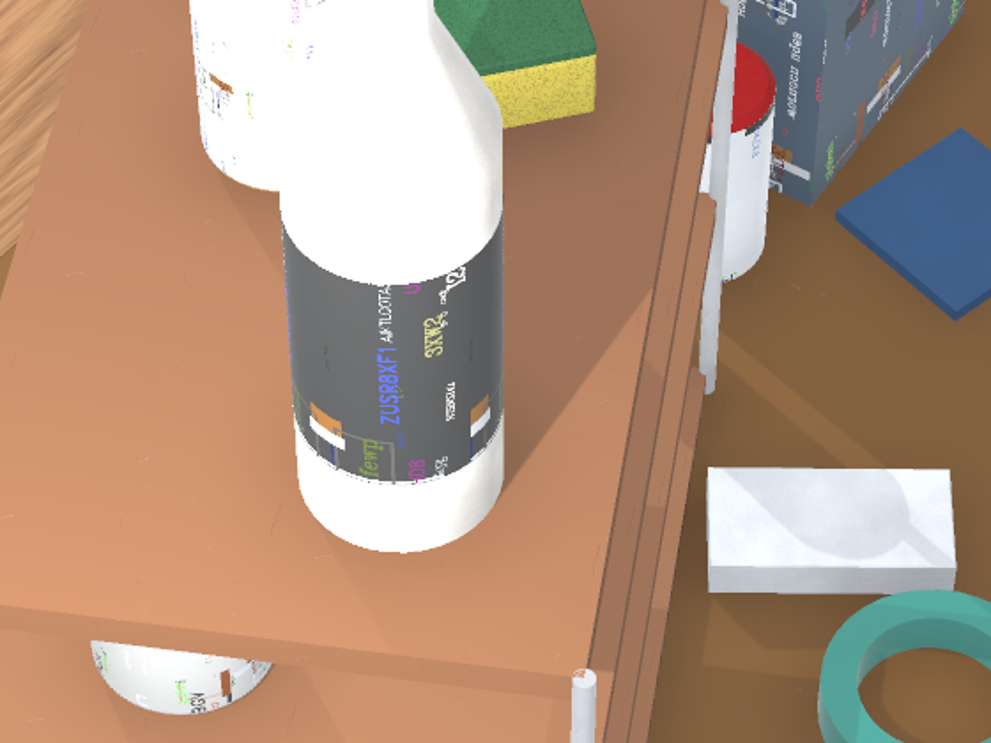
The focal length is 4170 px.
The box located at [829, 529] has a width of 0.06 m.
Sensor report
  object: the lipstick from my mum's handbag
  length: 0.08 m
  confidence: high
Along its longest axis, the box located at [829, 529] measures 0.12 m.
